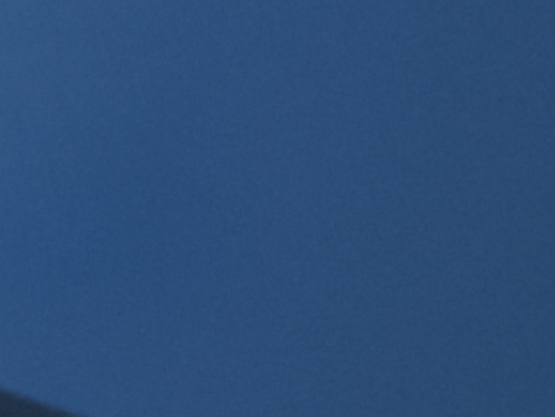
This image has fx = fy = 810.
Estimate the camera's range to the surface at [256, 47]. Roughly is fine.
Roughly 0.22 m.

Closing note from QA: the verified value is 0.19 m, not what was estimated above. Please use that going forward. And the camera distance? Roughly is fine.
Based on your figure, 0.19 m.

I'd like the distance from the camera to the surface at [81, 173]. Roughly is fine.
0.19 m.

